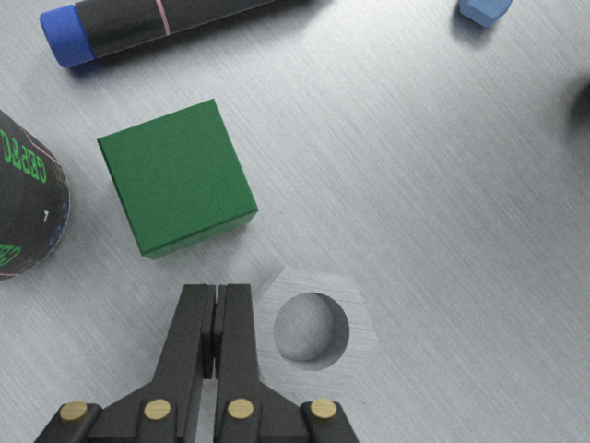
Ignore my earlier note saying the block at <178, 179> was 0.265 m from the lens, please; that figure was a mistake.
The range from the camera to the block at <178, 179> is 0.141 m.
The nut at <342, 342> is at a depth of 0.166 m.
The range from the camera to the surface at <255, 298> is 0.169 m.
